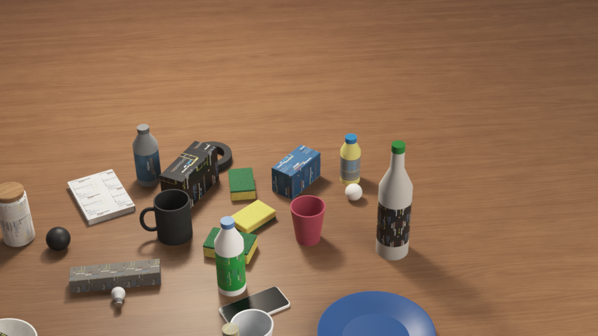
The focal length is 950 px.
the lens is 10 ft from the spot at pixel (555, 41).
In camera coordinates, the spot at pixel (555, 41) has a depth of 10 ft.
